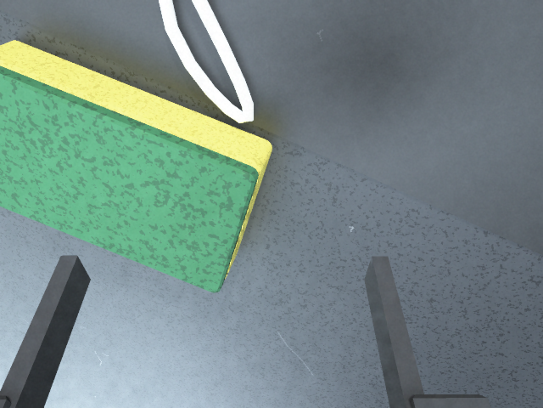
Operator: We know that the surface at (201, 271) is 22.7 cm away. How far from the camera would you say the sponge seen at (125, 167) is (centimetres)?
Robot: Depth: 19.2 cm.
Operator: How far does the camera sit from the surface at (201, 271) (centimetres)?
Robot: No need to estimate: it's 22.7 cm.
